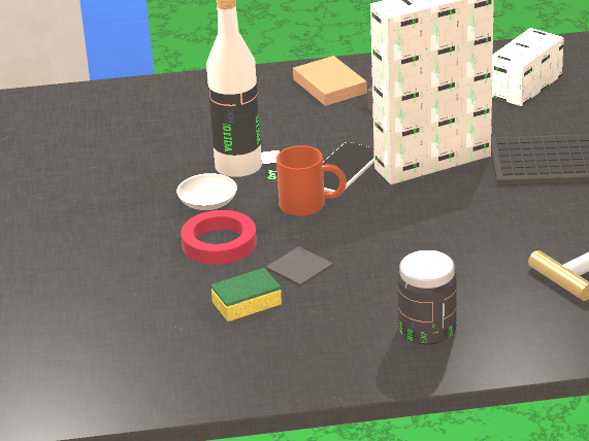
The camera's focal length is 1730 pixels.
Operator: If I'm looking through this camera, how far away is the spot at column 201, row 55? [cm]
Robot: 501 centimetres.
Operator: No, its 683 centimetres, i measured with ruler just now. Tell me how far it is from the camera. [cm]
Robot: 683 centimetres.
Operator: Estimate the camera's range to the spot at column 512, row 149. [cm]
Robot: 377 centimetres.
